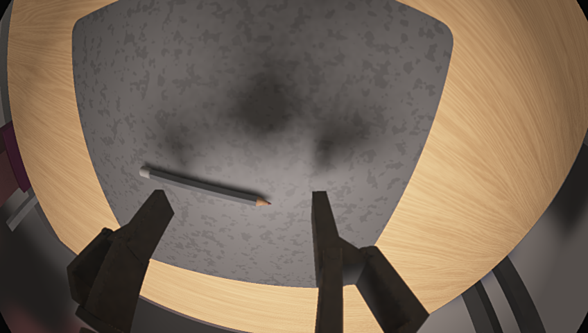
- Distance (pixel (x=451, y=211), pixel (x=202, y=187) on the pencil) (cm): 23
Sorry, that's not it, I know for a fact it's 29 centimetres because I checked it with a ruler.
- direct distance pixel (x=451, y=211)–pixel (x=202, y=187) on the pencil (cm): 29
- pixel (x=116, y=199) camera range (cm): 20
